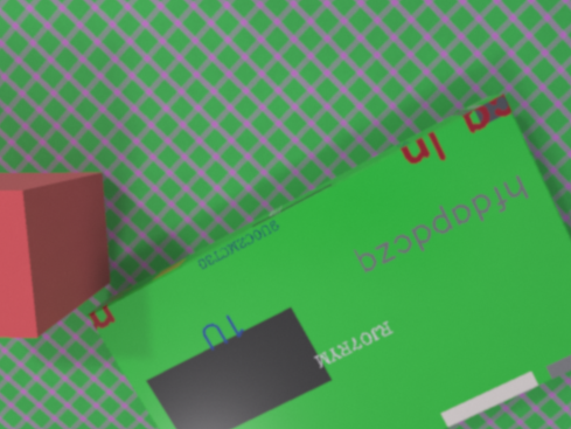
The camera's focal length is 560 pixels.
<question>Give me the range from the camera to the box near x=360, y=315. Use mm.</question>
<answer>208</answer>
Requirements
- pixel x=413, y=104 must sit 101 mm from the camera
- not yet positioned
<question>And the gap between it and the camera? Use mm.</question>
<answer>215</answer>
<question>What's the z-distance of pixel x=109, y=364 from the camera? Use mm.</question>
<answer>240</answer>
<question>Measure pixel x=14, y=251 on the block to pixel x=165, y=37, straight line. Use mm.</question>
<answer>98</answer>
